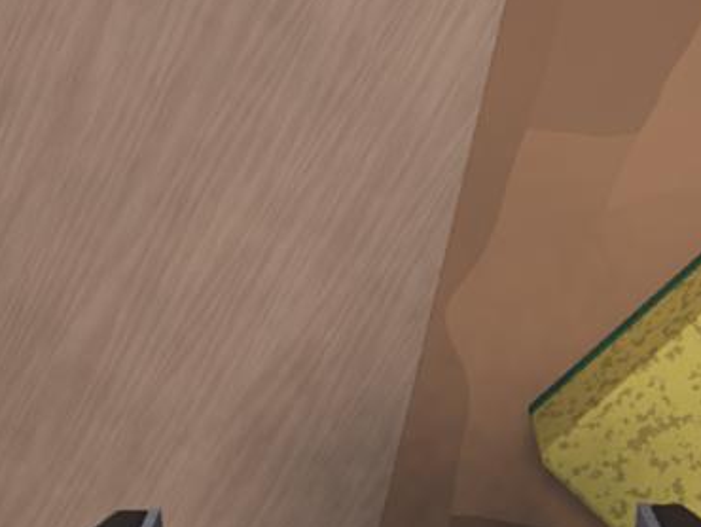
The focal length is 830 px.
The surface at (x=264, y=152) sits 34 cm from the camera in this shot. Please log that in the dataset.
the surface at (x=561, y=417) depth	32 cm
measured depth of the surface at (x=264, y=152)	34 cm
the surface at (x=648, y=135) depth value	32 cm
